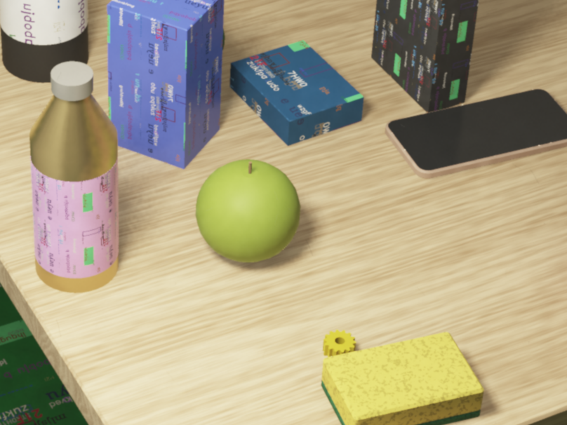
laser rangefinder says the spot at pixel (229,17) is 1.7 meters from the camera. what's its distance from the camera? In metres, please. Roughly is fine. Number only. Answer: 1.7
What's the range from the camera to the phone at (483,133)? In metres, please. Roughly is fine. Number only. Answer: 1.6
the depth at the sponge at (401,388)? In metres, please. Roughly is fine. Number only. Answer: 1.3
